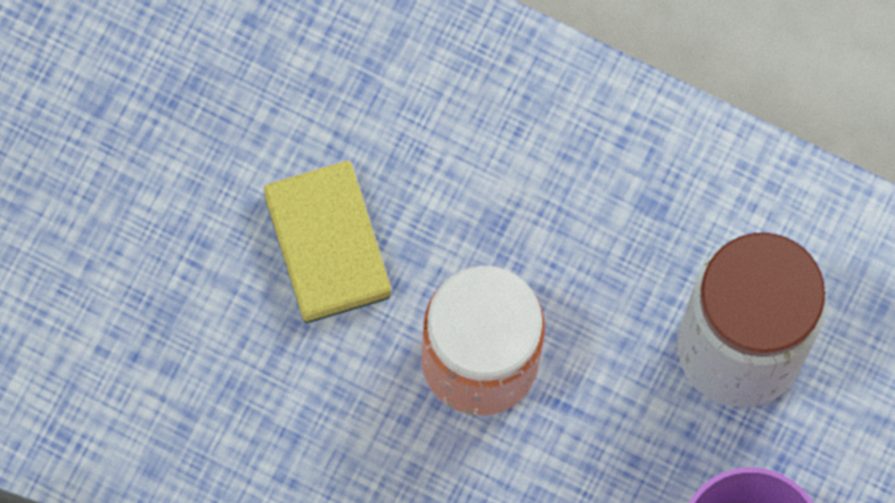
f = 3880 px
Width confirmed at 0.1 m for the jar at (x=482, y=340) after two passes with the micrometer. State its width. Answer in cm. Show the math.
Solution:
True size ≈ 10.0 cm (your figure)
No estimate is needed, so the answer is 10.0 cm.
